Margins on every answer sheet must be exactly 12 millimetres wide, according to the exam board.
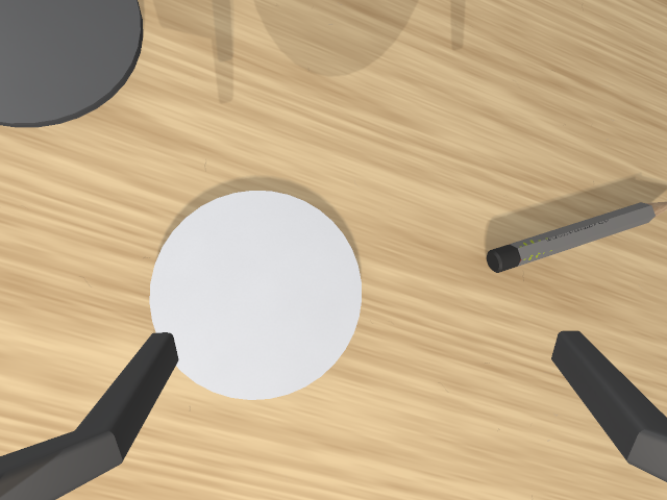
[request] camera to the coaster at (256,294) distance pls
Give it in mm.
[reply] about 161 millimetres
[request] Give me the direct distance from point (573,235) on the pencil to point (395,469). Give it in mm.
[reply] about 132 millimetres
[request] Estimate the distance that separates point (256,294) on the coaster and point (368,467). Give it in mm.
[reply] about 86 millimetres
